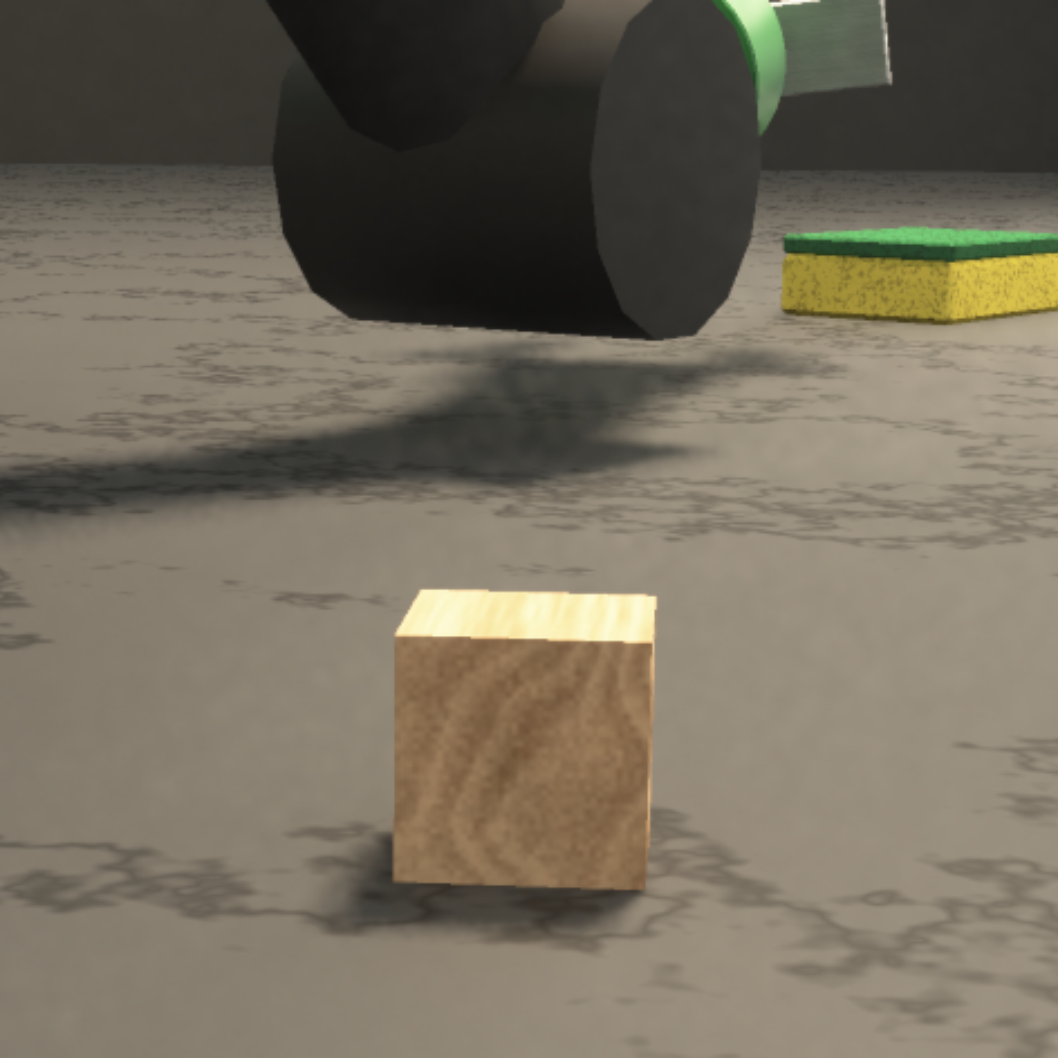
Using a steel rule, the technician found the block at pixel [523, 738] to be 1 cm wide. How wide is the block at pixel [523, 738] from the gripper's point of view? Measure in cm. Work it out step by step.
Actual span = 1.0 cm (from the question)
No estimate is needed, so the answer is 1.0 cm.
